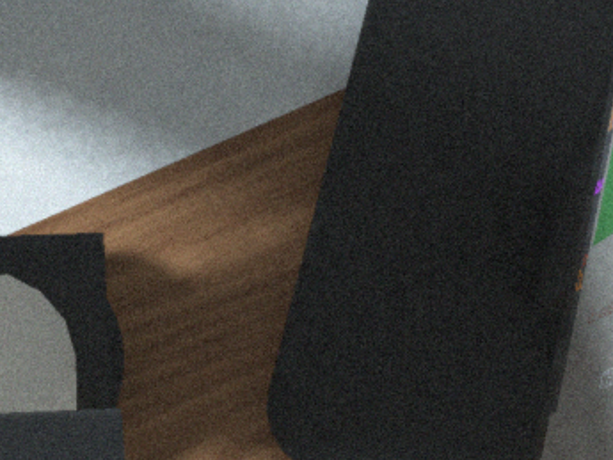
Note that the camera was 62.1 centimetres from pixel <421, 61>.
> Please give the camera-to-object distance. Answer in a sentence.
The distance between the lens and pixel <421, 61> is 62.1 centimetres.
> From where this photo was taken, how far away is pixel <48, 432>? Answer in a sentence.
Measured from the camera, pixel <48, 432> is 31.1 centimetres away.
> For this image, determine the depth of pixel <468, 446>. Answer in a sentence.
The z-distance from the camera to pixel <468, 446> is 59 centimetres.
